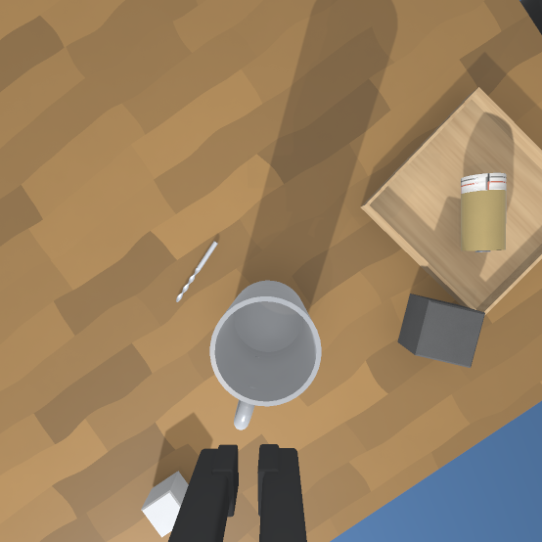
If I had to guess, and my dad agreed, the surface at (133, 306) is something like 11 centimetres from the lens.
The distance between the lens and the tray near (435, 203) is 33.4 centimetres.
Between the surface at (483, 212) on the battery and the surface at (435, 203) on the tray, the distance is 4.2 centimetres.
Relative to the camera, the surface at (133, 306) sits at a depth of 34.4 centimetres.
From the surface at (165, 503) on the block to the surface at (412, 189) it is 34.1 centimetres.
